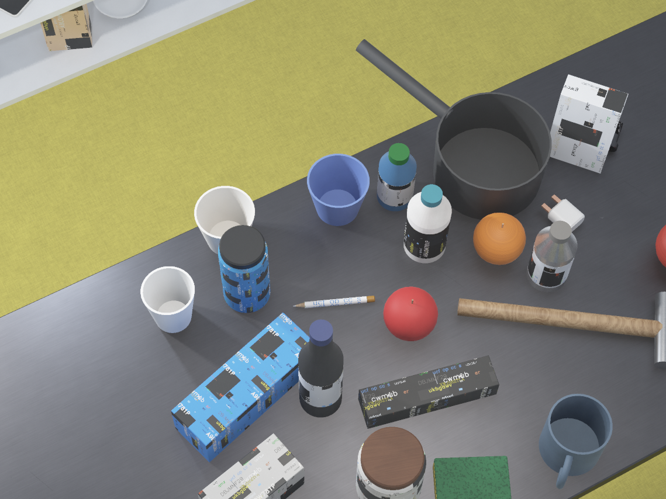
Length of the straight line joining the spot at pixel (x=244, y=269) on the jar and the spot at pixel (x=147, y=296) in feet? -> 0.5 feet
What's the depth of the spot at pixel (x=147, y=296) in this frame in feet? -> 6.5 feet
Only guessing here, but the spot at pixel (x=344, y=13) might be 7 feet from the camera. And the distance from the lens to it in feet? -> 10.7 feet
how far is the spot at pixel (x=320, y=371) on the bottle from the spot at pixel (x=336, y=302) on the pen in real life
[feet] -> 0.7 feet
